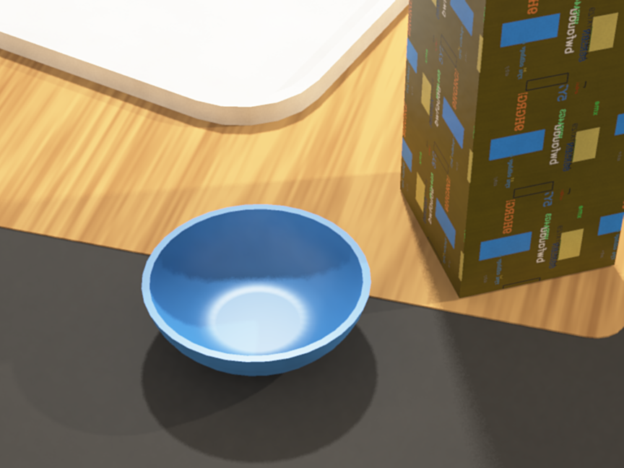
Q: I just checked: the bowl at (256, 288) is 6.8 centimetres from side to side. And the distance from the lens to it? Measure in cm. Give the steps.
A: Actual span = 6.8 cm, as given
Opposite edges: (142, 289), (369, 289)
Span in pixels = 369 - 142 = 227 px
Focal length ~ 1510 px
Depth = focal length * actual span / span in pixels = 1510 * 6.8 / 227 = 45.2 cm
